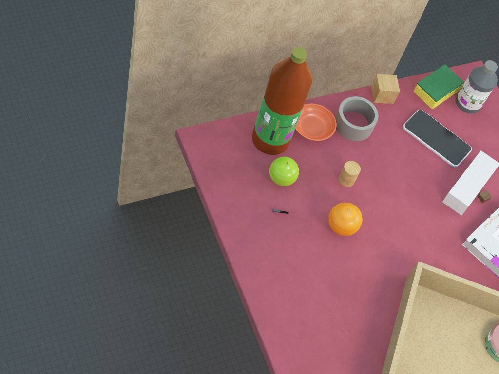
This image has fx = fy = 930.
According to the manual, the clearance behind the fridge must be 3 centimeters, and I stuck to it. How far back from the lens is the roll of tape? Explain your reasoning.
Physical size ≈ 9.1 cm
Edge pixels: (338, 110), (374, 127)
Size in pixels = √((374 − 338)² + (127 − 110)²) = 40 px
Depth = focal length × physical size ÷ size in pixels = 930 × 9.1 ÷ 40 = 211.6 cm
